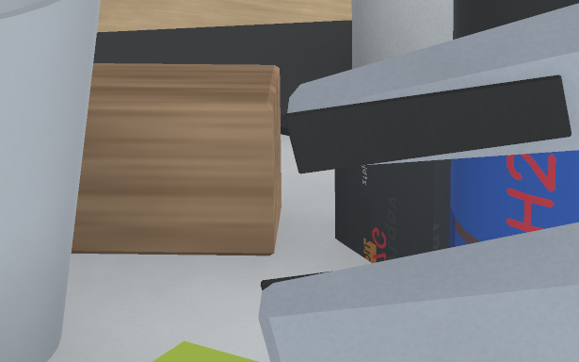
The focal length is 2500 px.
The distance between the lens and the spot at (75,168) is 54 centimeters.
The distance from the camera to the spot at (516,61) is 34 centimeters.
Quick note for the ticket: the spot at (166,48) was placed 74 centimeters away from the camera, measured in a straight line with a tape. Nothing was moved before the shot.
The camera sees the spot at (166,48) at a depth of 74 centimeters.
